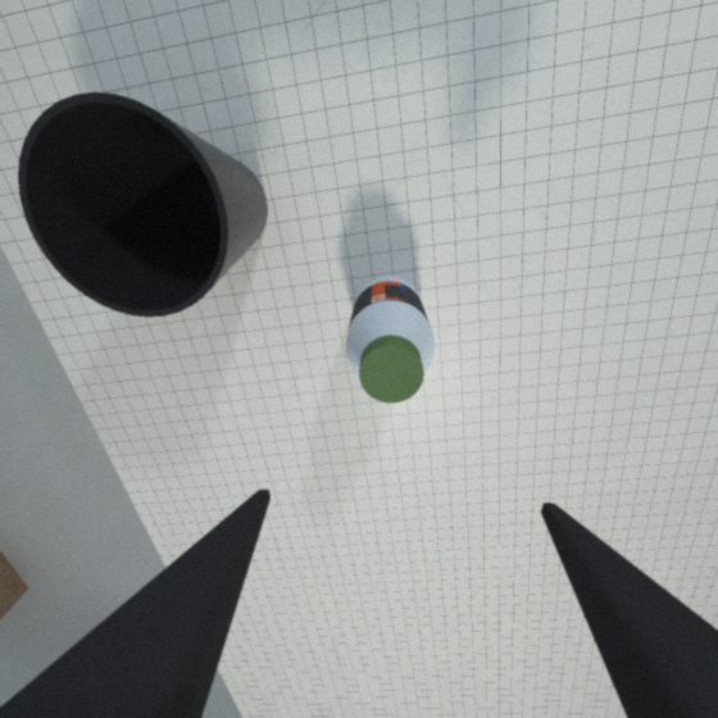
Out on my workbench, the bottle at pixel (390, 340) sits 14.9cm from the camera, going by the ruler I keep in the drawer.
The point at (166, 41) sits 18.1cm from the camera.
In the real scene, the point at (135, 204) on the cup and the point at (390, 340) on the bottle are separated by 13.5cm, point to point.
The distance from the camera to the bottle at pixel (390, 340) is 14.9cm.
